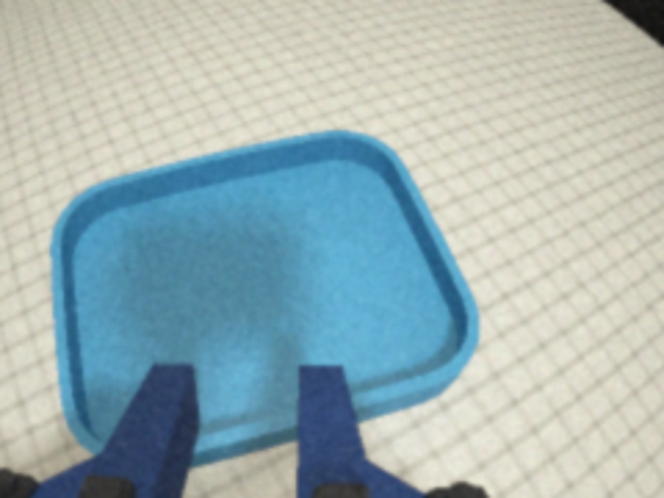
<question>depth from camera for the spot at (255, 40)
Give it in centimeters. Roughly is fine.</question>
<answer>It's 22 cm away.</answer>
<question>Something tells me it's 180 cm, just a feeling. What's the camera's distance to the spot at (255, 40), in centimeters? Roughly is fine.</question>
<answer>It's roughly 22 cm from the lens.</answer>
